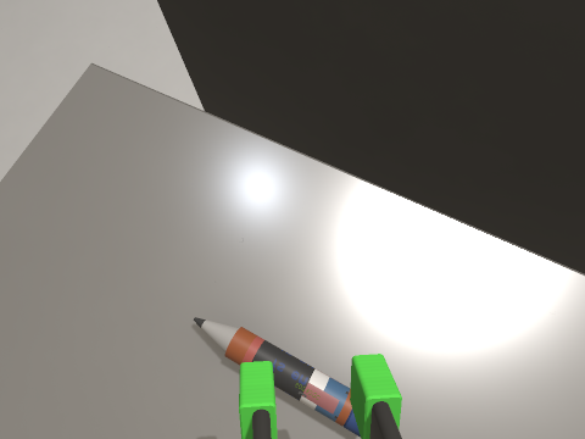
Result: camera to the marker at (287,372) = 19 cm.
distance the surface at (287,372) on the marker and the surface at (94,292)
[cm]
11.3 centimetres
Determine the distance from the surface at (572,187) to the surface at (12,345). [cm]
35.2 centimetres
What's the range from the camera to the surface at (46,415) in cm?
20.3 centimetres
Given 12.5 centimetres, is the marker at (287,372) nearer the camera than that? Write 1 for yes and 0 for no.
0
